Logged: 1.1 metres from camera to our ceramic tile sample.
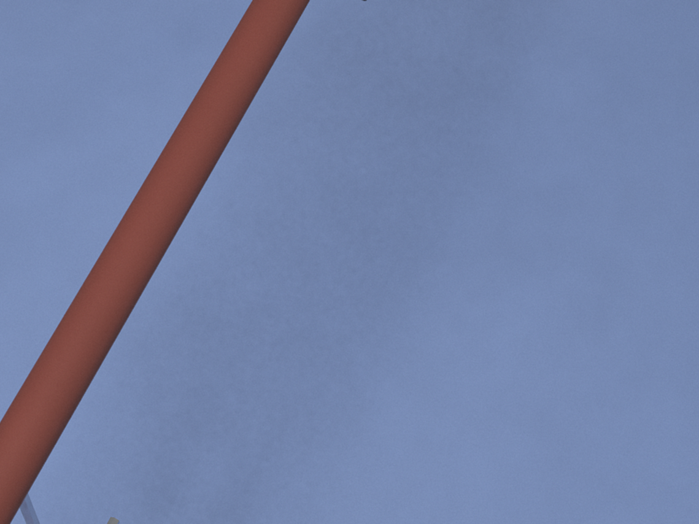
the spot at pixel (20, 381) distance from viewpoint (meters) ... 0.519
